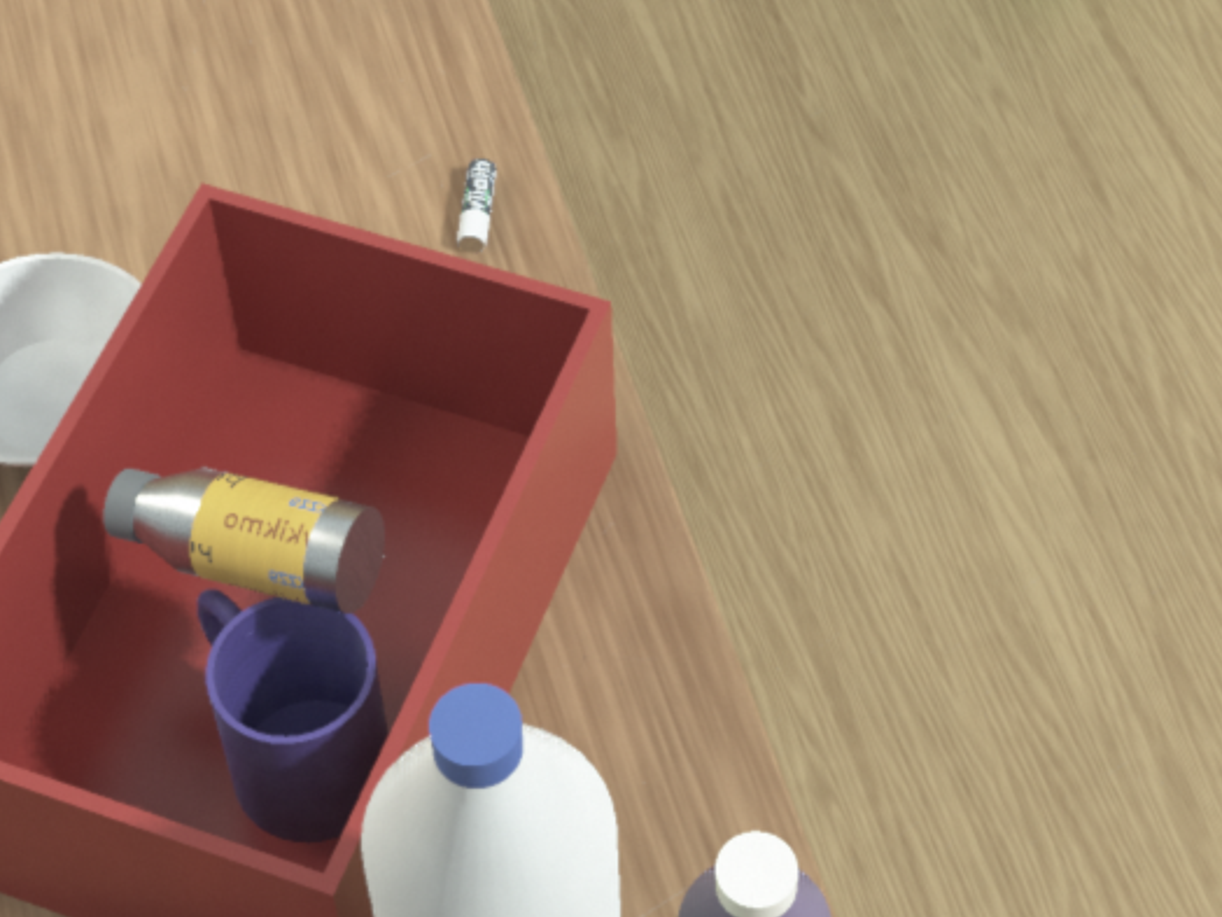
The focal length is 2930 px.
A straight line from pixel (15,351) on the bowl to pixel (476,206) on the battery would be 0.24 m long.
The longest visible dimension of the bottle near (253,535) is 0.12 m.
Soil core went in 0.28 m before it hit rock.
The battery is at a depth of 1.46 m.
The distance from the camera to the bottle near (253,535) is 1.21 m.
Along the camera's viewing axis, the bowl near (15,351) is 1.42 m out.
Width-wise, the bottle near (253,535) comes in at 0.04 m.
